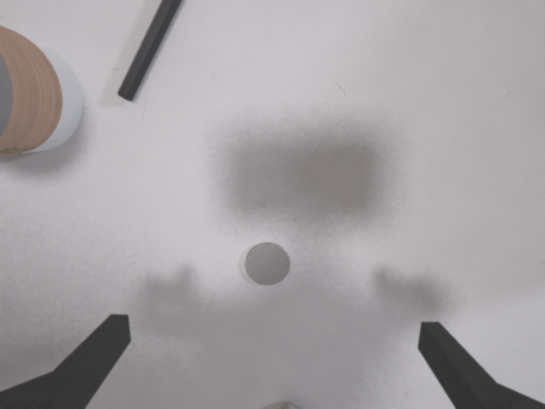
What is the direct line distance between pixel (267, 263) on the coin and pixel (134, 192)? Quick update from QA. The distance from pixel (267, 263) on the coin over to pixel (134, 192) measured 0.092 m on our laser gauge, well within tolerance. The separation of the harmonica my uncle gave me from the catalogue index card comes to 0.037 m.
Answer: 0.092 m
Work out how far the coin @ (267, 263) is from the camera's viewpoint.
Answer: 0.202 m
